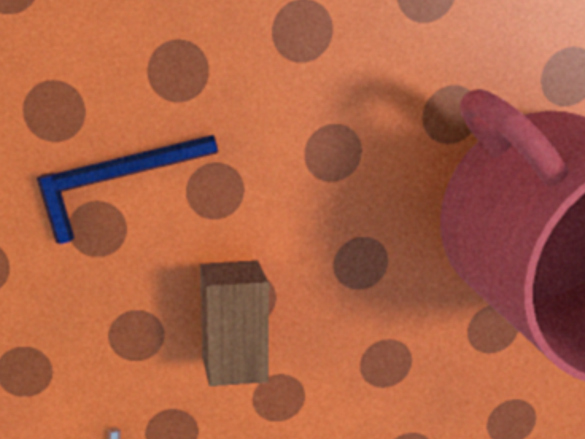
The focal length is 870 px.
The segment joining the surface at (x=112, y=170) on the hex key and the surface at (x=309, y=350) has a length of 5 in.
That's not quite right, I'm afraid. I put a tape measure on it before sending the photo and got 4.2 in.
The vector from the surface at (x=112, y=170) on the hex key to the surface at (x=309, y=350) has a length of 4.2 in.
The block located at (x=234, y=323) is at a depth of 12.1 in.
